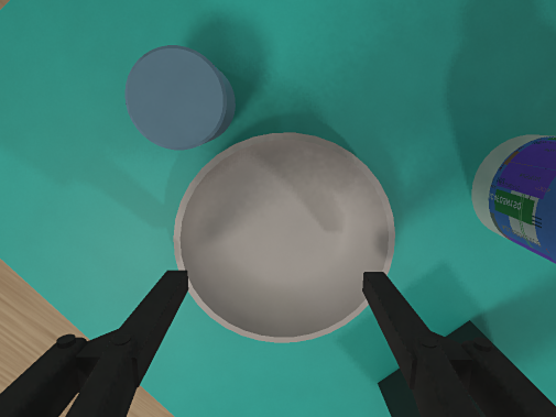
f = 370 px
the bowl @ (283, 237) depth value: 188 mm.
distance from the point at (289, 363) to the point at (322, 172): 113 mm.
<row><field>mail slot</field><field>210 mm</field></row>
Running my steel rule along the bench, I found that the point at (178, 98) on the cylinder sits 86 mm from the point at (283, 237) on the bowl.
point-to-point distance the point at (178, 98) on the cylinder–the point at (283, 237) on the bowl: 86 mm.
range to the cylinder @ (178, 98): 135 mm.
